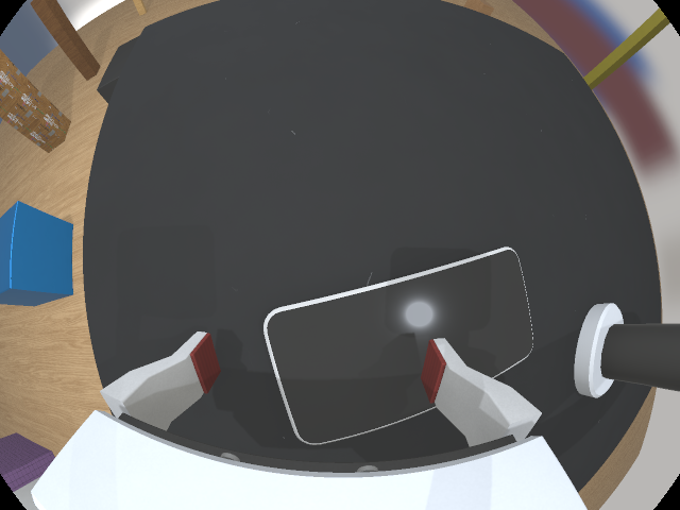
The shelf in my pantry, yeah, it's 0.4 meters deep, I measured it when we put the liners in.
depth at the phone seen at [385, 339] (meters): 0.115
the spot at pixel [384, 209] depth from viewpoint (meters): 0.135
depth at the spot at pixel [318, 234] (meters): 0.128
